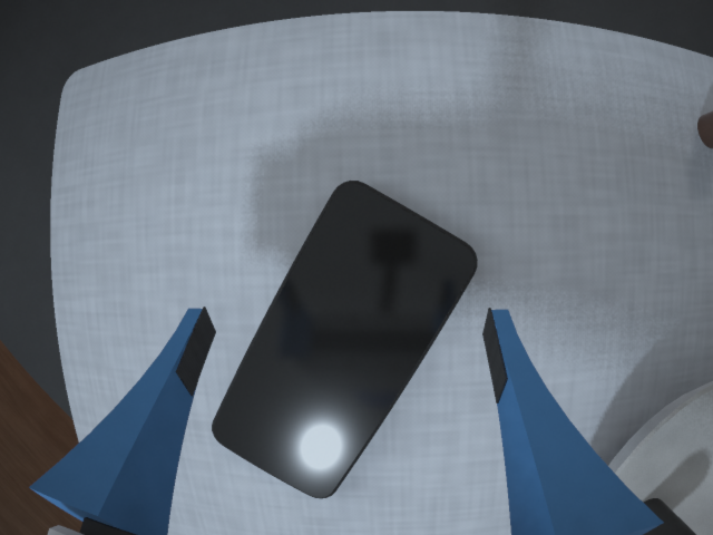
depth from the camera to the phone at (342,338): 185 millimeters
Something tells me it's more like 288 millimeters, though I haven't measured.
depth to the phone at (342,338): 185 millimeters
